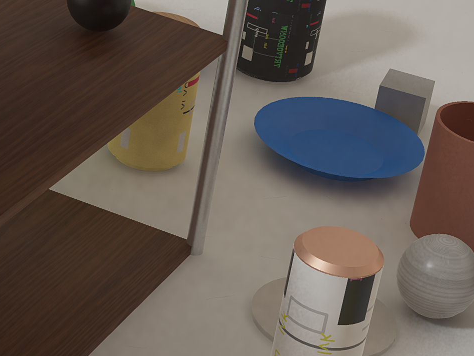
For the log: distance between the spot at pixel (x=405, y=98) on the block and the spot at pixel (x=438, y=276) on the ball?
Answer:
30.2 centimetres
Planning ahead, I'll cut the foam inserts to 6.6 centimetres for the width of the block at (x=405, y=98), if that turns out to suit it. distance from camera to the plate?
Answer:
139.9 centimetres
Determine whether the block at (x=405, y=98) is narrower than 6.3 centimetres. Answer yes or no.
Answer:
Yes
